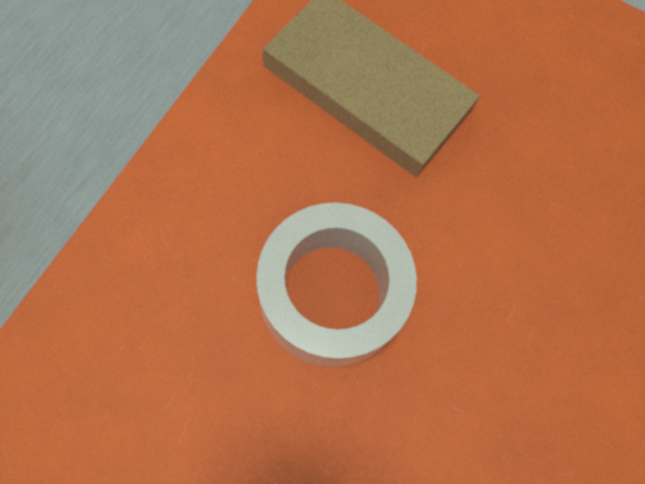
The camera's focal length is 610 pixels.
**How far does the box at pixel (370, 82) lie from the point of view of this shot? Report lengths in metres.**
Its depth is about 0.515 meters.

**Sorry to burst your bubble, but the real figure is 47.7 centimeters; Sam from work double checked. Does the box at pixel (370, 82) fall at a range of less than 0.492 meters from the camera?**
yes

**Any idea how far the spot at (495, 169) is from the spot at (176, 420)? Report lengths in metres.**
I get 0.307 meters.

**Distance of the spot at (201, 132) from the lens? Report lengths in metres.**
The camera is 0.481 meters from the spot at (201, 132).

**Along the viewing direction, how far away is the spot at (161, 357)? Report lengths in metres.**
0.423 meters from the camera.

